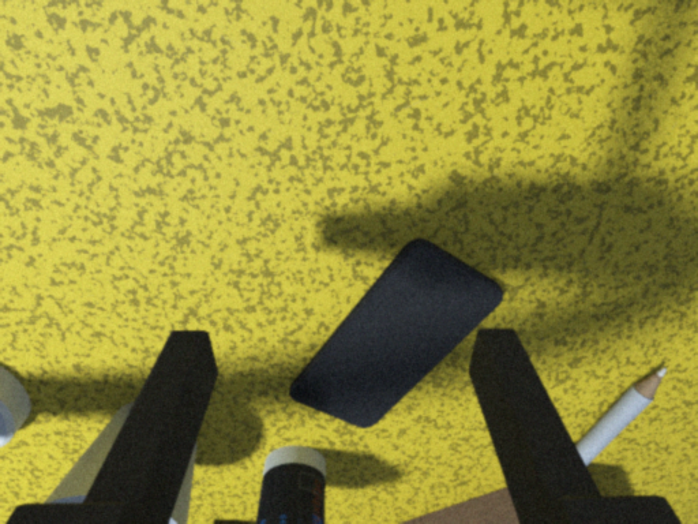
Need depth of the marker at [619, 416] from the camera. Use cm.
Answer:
Roughly 30.5cm
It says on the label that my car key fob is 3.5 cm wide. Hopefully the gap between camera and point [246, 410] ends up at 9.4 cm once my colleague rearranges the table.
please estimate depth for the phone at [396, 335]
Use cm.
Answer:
Roughly 26.1cm
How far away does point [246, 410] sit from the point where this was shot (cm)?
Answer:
Roughly 30.5cm
